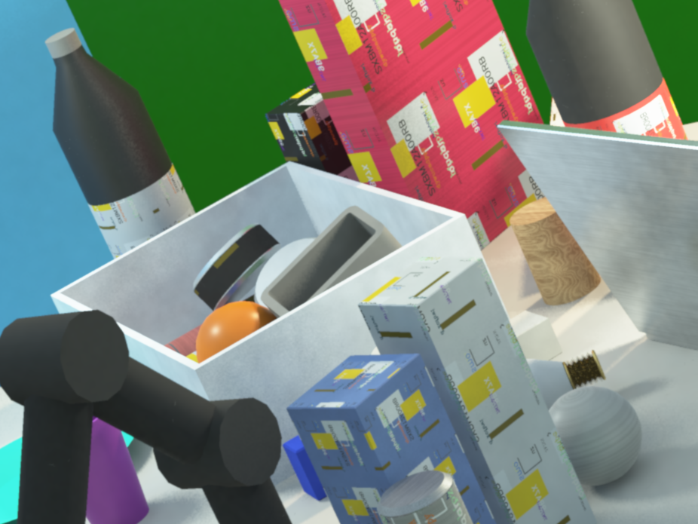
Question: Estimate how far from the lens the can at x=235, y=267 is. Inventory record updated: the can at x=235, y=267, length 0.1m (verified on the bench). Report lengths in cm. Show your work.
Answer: Real size ≈ 10.0 cm, as given
Edge pixels: (204, 301), (270, 234)
Apparent size = √((270 − 204)² + (301 − 234)²) = 94 px
Focal length ≈ 2950 px
Depth = focal length × real size / apparent size = 2950 × 10.0 / 94 = 313.8 cm
